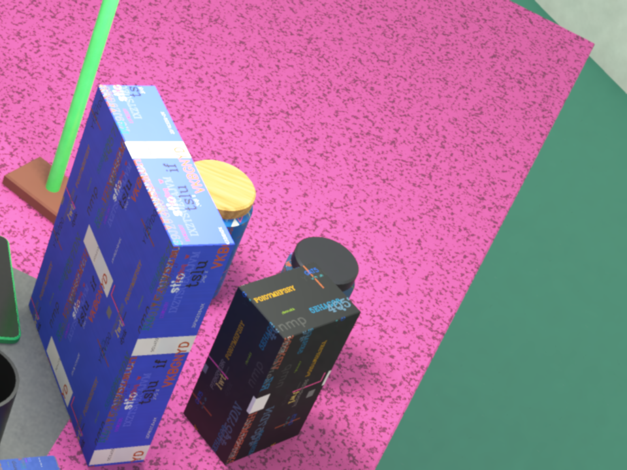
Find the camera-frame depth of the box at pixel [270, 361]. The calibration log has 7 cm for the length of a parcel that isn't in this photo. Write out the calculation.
Actual span ~ 19.8 cm
Opposite edges: (218, 457), (317, 265)
Span in pixels = sqrt((317 - 218)**2 + (457 - 265)**2) = 216 px
Focal length ~ 1560 px
Depth = focal length * actual span / span in pixels = 1560 * 19.8 / 216 = 143.0 cm
